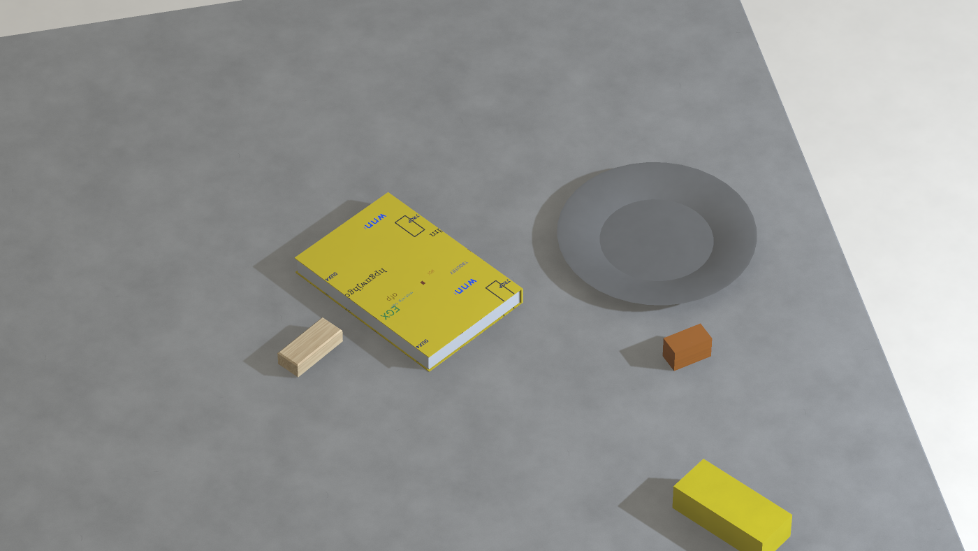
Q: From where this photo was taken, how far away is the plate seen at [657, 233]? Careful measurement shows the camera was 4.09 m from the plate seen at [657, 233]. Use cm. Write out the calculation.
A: Distance = 409.0 cm (from the question)
So the depth is 409.0 cm.
